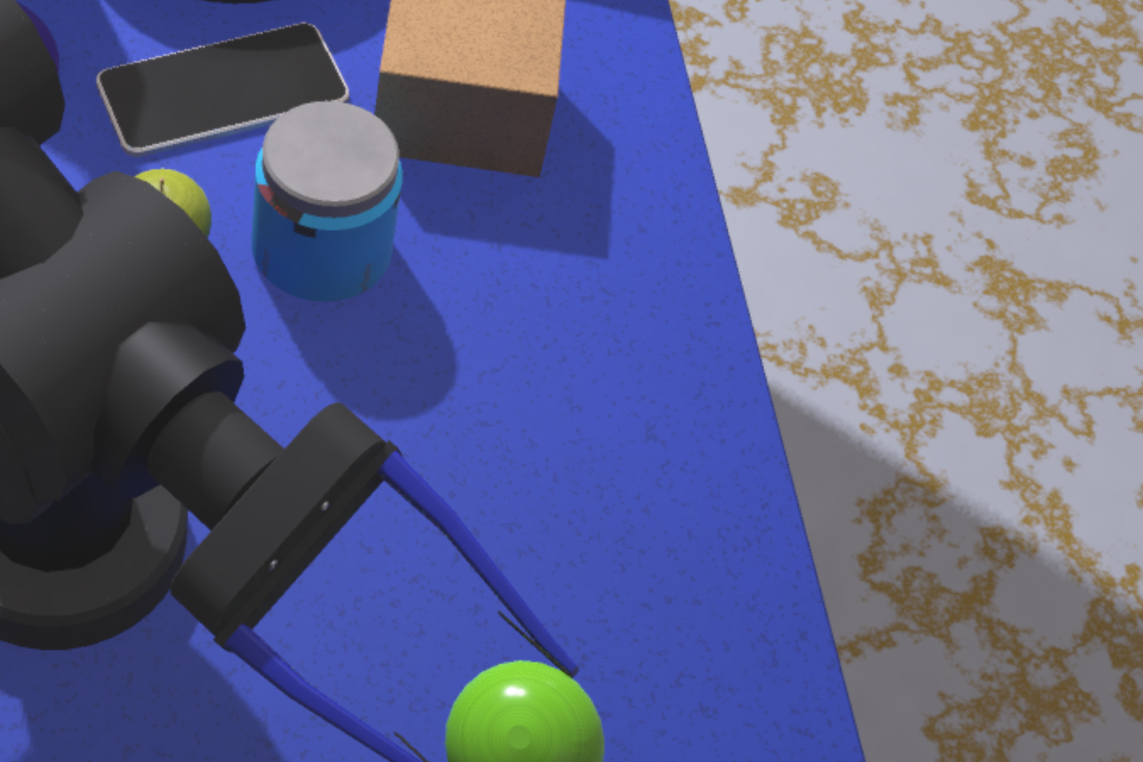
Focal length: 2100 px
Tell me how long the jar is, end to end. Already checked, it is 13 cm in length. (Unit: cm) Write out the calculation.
Real span = 13.0 cm (given)
There's nothing to calculate: the length is 13.0 cm.
